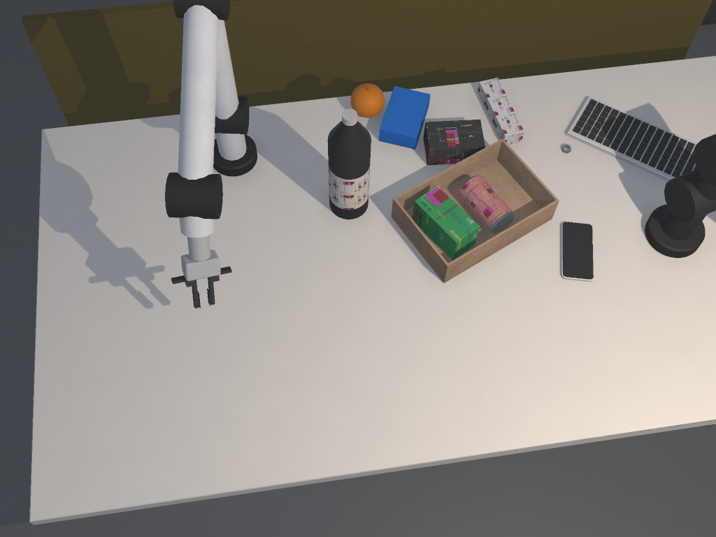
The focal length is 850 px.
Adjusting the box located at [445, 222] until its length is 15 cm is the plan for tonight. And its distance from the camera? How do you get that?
Actual span ≈ 15.2 cm
Endpoints: (420, 197), (470, 247)
Apparent span = √((470 − 420)² + (247 − 197)²) = 71 px
Depth = focal length × actual span ÷ apparent span = 850 × 15.2 ÷ 71 = 182.0 cm
